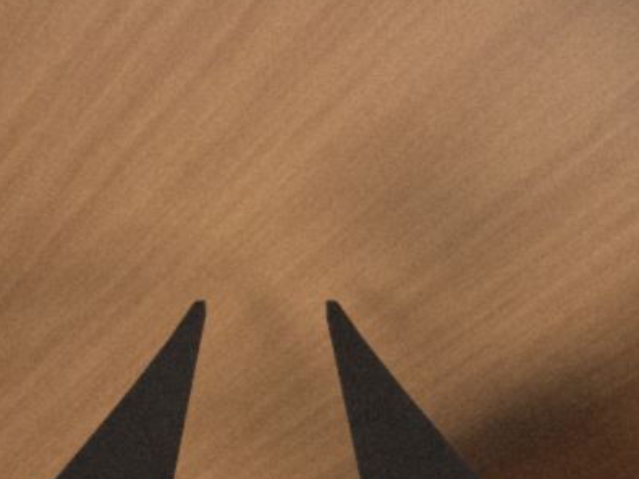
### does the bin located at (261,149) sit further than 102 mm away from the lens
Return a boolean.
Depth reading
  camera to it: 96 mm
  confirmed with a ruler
False

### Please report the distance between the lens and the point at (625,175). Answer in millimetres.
108

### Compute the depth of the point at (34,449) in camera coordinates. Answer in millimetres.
132

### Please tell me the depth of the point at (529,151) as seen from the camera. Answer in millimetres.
103

